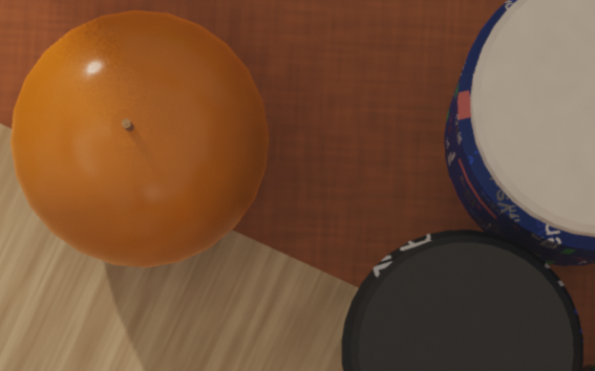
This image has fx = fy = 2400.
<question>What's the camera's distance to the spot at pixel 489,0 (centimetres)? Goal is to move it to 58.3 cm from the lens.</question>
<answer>around 73 cm</answer>
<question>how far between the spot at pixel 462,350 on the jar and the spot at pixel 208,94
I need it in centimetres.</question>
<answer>around 10.6 cm</answer>
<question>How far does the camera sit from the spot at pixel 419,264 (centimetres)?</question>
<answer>around 62.5 cm</answer>
